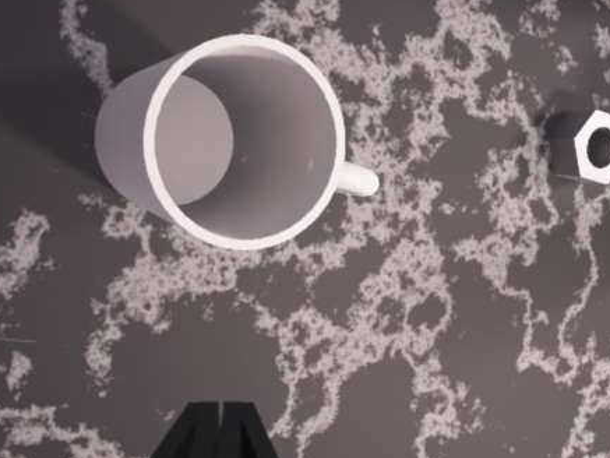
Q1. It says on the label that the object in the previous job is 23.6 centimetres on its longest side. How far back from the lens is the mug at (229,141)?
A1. 30.9 centimetres

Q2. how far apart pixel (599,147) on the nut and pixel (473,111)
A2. 9.1 centimetres

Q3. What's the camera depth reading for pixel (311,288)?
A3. 34.2 centimetres

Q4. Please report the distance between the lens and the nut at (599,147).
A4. 40.3 centimetres

